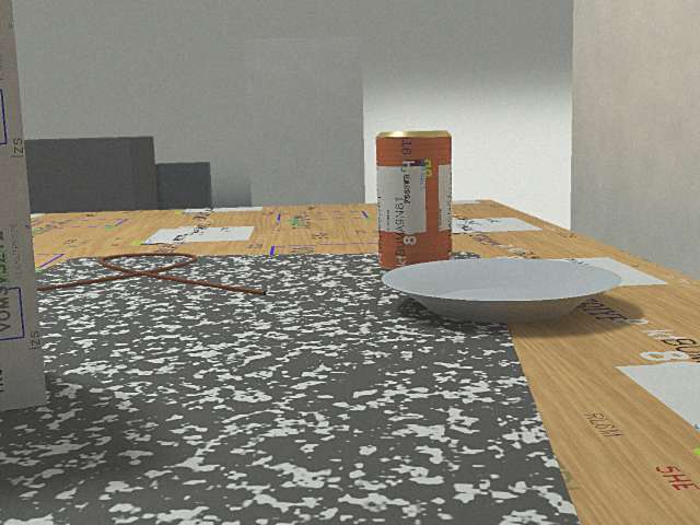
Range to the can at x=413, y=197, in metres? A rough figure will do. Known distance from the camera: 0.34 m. 0.34 m
